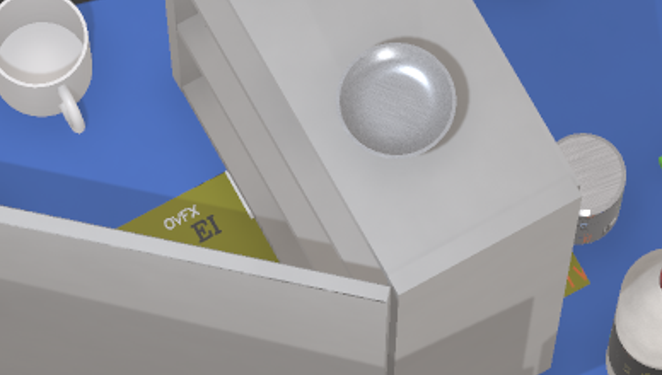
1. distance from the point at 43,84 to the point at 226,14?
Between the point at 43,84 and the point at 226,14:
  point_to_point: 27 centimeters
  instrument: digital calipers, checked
I'll go with the given 27 centimeters.
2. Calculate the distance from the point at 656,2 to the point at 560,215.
Straight line: 52 centimeters.
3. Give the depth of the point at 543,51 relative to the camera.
Depth: 368 centimeters.
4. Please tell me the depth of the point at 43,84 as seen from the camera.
Depth: 360 centimeters.
